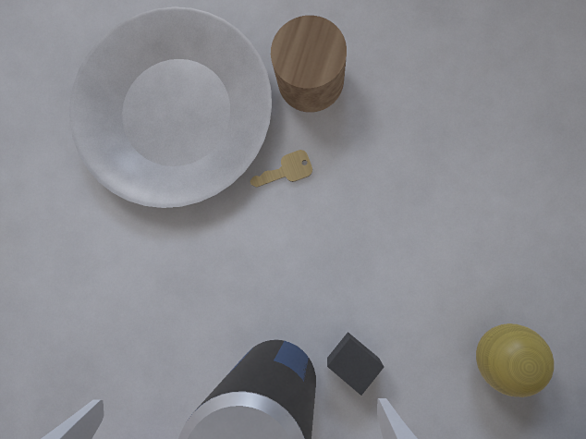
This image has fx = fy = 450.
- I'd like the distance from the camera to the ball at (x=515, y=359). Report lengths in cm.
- I'd estimate 25.6 cm.
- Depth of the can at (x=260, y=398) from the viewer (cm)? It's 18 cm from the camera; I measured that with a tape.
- That's 18 cm.
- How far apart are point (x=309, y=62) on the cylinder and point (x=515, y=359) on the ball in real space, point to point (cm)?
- Straight line: 21.6 cm.
